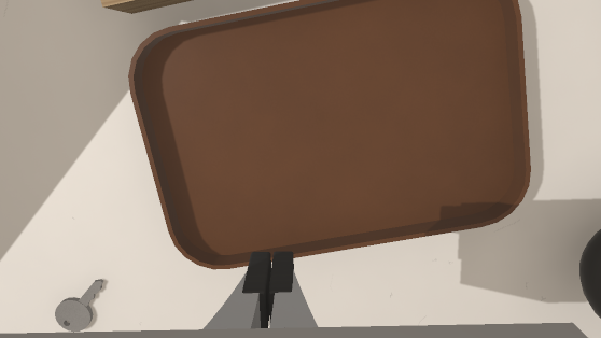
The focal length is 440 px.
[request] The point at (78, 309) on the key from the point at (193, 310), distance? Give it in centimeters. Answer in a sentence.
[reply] From the point at (78, 309) on the key to the point at (193, 310) it is 6.8 centimeters.
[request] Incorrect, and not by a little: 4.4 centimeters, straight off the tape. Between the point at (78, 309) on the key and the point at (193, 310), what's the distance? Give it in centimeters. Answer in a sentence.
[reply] The Euclidean distance from the point at (78, 309) on the key to the point at (193, 310) measures 4.4 centimeters.
